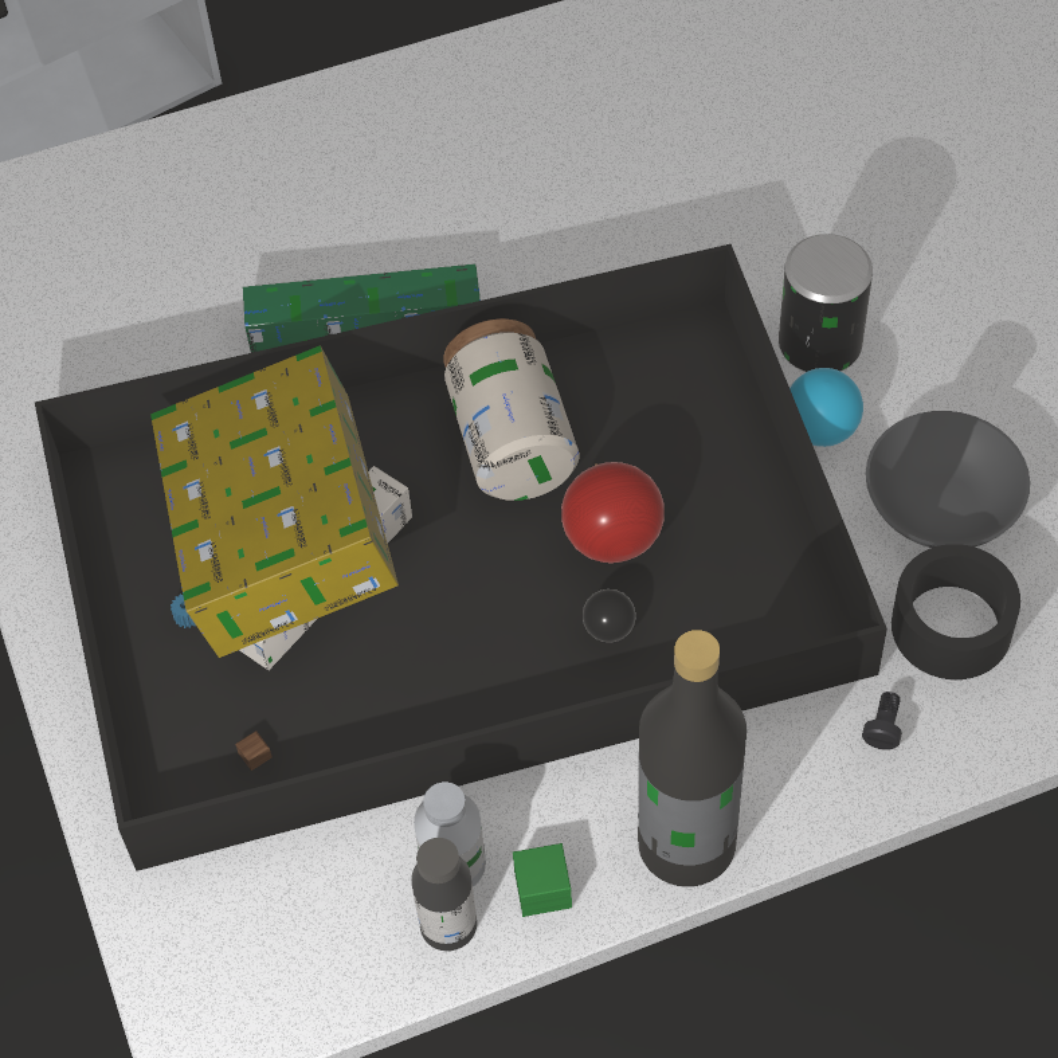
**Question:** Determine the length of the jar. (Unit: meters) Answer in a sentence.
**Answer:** The overall length of the jar works out to 0.15 m.

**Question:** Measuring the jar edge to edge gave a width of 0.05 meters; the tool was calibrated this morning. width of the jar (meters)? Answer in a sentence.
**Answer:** The true width of the jar is 0.05 m.

